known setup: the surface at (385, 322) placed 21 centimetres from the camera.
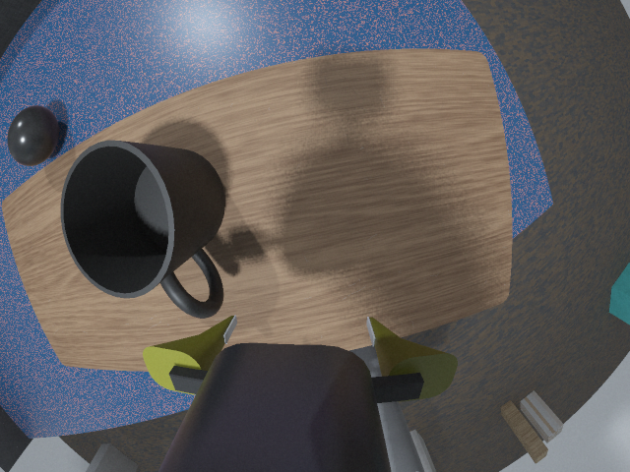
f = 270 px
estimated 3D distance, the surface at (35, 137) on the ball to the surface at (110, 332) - 19.9 centimetres
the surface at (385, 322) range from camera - 21 centimetres
